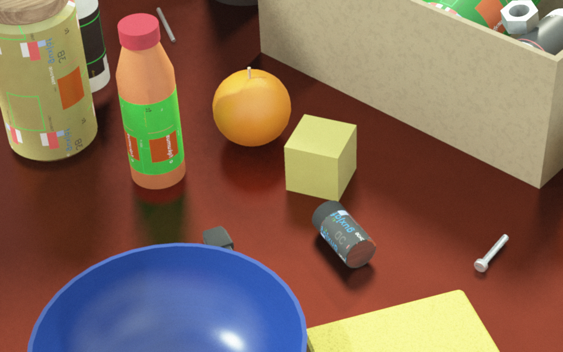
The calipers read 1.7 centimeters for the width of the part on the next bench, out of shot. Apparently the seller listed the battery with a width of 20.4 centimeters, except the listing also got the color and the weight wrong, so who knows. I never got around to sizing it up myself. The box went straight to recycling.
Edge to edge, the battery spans 2.5 centimeters.
